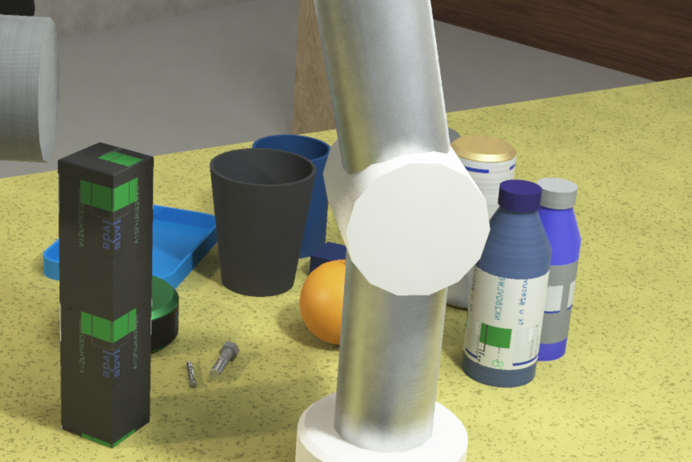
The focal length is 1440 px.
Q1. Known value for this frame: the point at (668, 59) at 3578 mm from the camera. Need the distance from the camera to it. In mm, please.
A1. 3578

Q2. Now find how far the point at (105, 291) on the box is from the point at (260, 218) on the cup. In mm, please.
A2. 214

